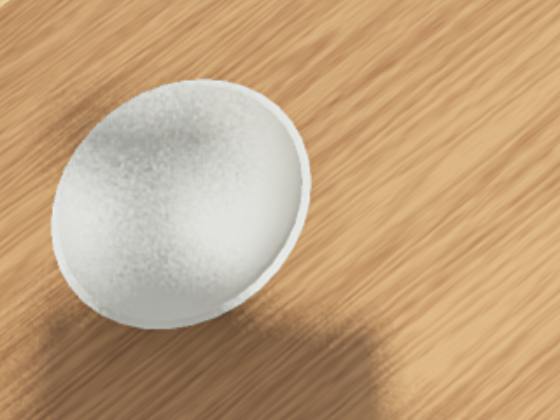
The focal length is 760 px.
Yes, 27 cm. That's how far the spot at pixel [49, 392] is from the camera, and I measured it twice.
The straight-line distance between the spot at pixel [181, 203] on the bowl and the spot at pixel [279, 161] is 4 cm.
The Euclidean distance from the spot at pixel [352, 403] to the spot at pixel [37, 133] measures 17 cm.
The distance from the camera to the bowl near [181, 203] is 28 cm.
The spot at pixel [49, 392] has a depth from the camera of 27 cm.
